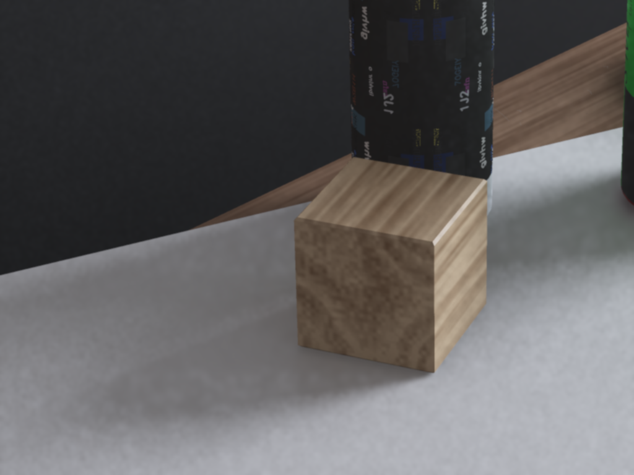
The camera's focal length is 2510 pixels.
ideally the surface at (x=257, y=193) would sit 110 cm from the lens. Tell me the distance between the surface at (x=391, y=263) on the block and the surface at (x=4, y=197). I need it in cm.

Roughly 53 cm in a straight line.

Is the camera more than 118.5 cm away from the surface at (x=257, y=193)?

yes

